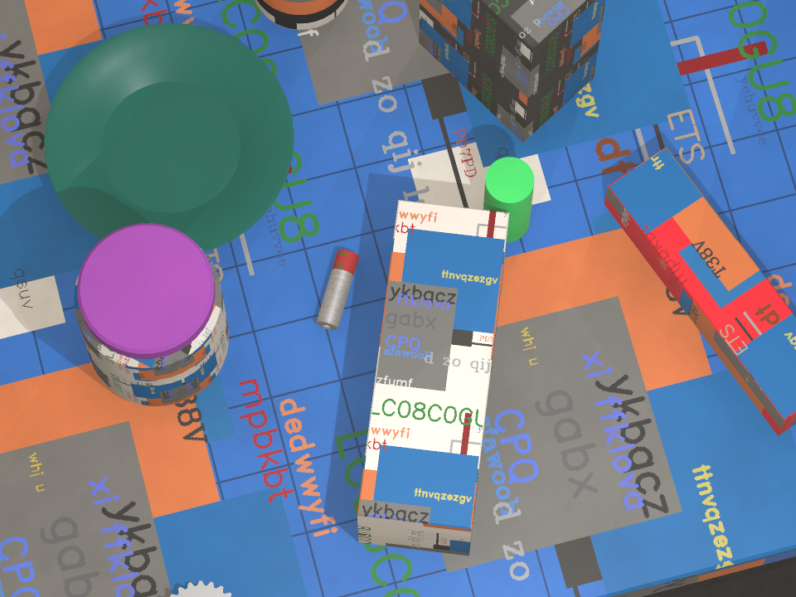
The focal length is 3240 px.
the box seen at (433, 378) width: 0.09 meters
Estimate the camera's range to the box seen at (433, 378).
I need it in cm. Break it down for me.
Real size: about 9.0 cm (your figure)
Endpoints: (377, 370), (489, 384)
Size in pixels = sqrt((489 - 377)^2 + (384 - 370)^2) = 113 px
Depth = focal length * real size / size in pixels = 3240 * 9.0 / 113 = 258.1 cm
